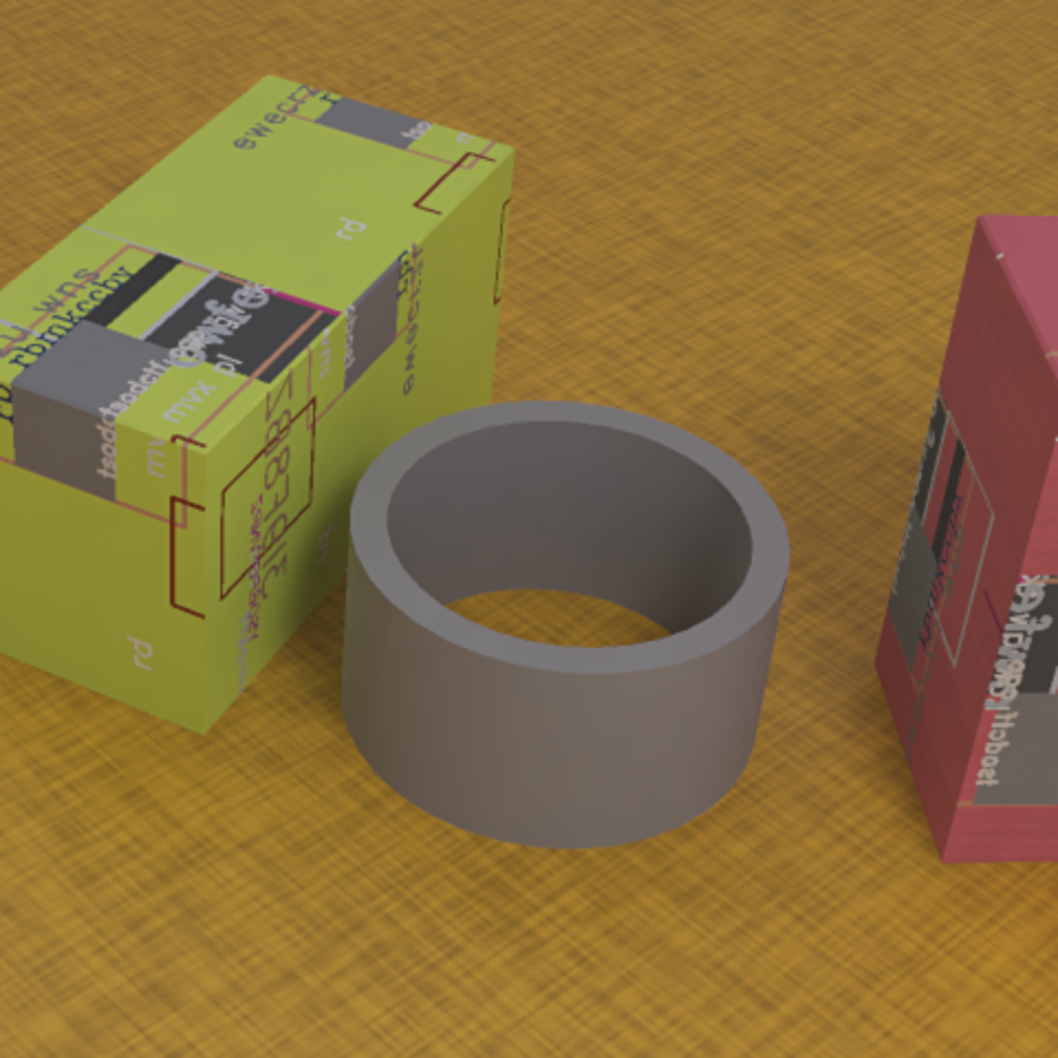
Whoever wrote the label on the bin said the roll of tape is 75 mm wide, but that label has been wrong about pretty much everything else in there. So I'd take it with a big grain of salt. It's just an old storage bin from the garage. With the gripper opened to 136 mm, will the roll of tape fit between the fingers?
Yes

